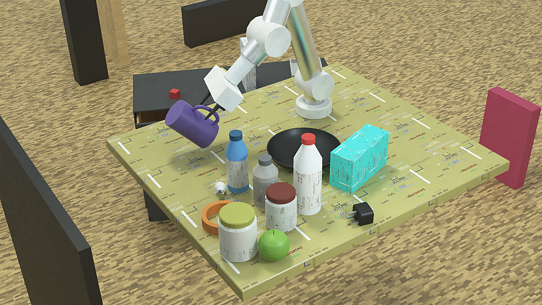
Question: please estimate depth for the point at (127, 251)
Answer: 103 inches

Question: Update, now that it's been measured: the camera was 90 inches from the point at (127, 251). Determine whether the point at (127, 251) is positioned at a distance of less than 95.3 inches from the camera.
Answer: yes

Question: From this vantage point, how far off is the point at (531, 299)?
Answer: 81.7 inches

